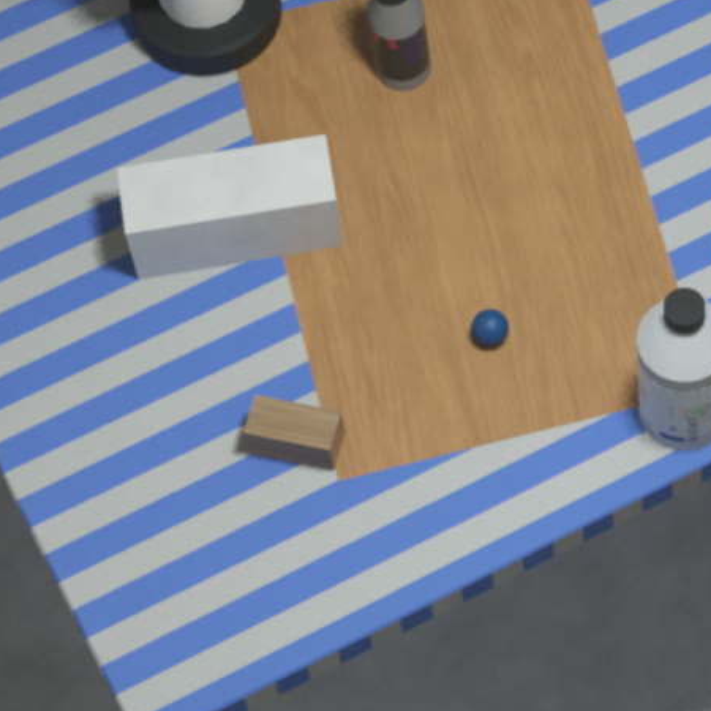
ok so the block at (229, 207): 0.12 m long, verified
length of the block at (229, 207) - 0.12 m
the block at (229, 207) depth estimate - 1.98 m
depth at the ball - 1.99 m
